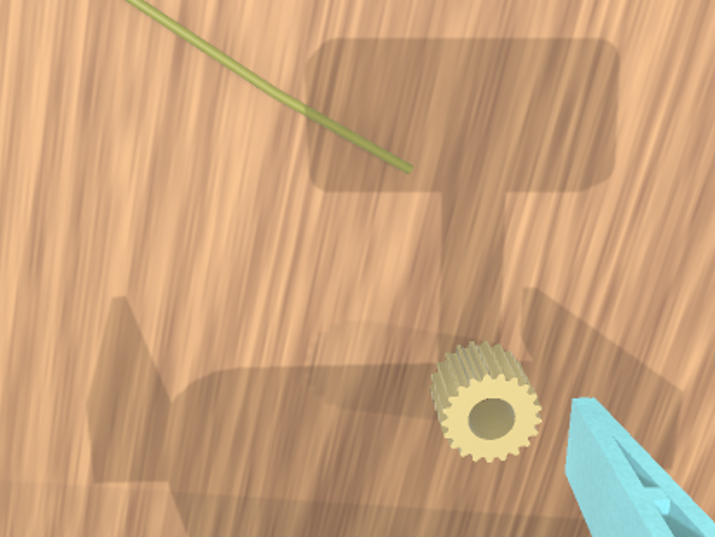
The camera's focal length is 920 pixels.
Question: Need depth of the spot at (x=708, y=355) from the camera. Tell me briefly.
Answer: The depth is 30.3 cm.

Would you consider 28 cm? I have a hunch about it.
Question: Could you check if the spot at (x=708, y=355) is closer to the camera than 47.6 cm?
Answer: yes

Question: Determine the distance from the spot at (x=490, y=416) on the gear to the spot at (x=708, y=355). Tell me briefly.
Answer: Roughly 7.4 cm in a straight line.

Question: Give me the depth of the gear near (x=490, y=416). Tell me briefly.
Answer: Depth: 29.4 cm.

